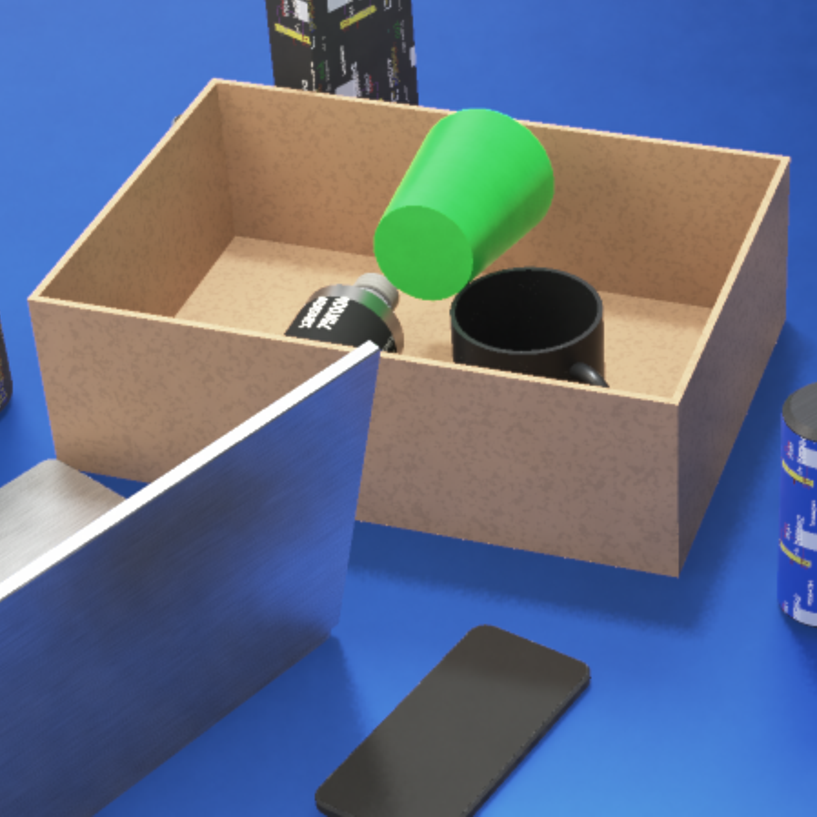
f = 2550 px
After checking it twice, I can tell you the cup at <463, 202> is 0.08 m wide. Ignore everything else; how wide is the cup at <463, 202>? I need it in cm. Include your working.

Physical size ≈ 8.0 cm (your figure)
Answer: 8.0 cm
